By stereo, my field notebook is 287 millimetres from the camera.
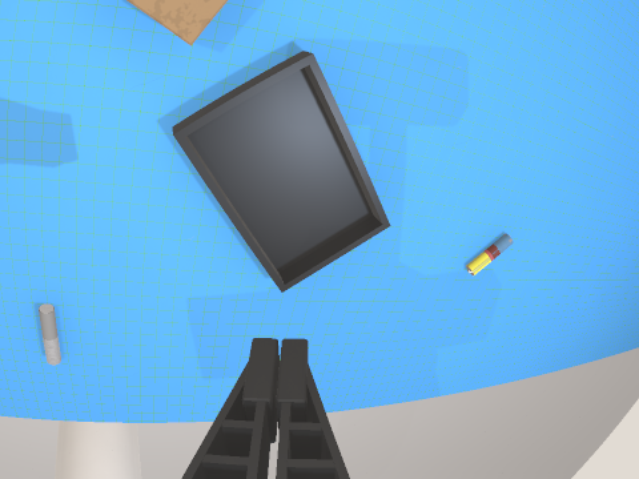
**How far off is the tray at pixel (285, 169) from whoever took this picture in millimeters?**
244

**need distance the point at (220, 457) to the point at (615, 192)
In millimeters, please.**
447

